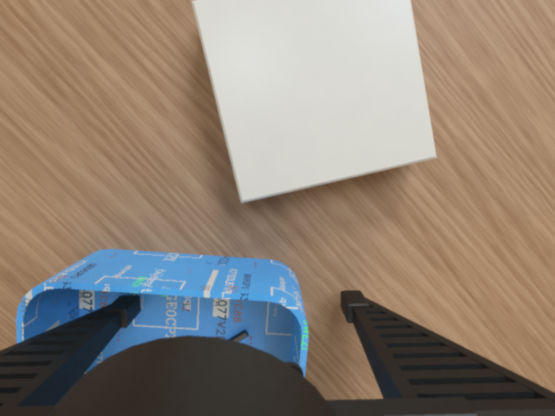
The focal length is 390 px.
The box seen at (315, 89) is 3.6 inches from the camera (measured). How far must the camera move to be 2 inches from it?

1.6 inches

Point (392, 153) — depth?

~3.7 inches

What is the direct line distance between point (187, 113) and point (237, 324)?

~2.5 inches

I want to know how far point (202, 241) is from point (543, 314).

~4.2 inches

